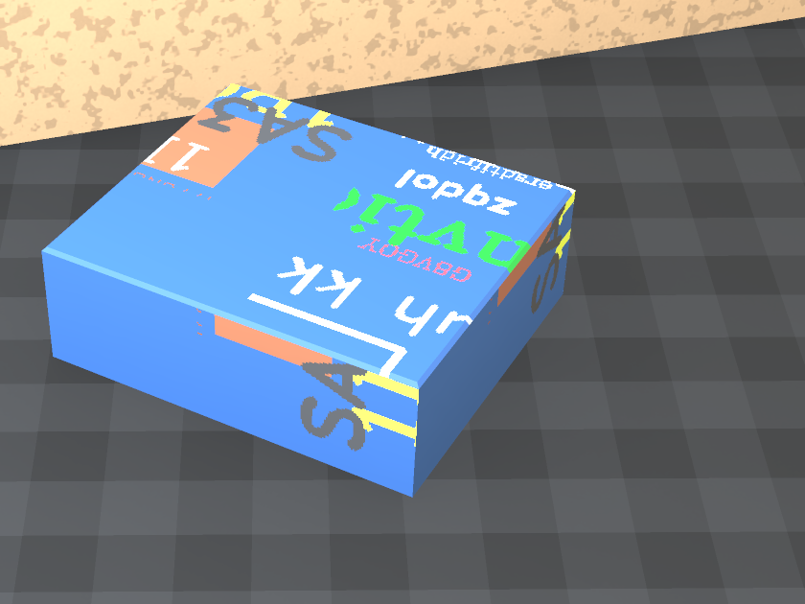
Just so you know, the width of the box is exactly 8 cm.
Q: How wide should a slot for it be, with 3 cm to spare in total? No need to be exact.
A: 11 cm
